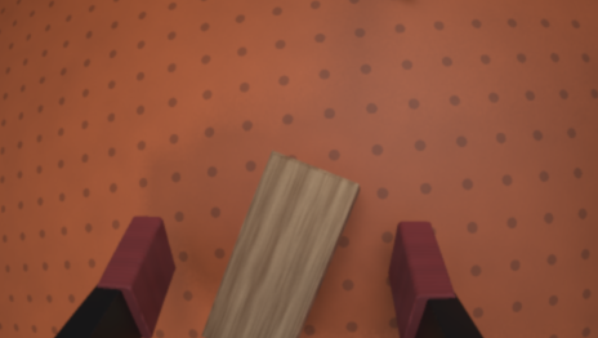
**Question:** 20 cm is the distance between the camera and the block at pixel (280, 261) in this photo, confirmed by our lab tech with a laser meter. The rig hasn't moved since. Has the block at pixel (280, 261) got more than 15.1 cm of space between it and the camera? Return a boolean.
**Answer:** true

